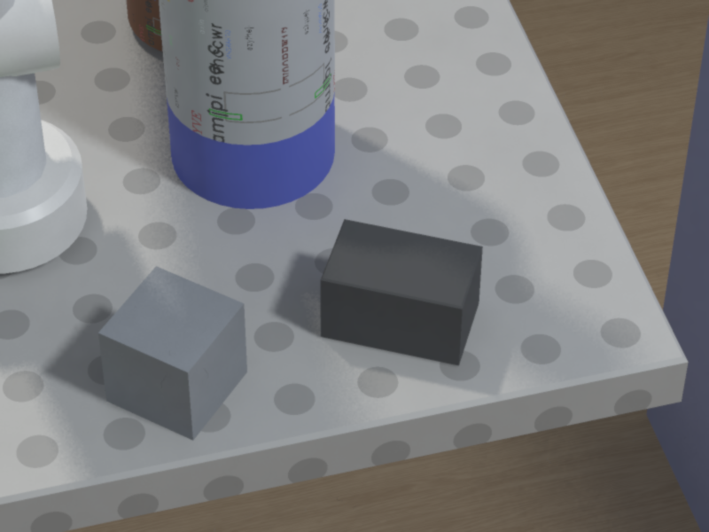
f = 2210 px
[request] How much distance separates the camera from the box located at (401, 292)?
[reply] Estimated at 0.912 m.
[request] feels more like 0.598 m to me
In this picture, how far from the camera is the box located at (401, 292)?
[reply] About 0.912 m.
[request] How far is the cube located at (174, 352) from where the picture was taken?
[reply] The depth is 0.881 m.
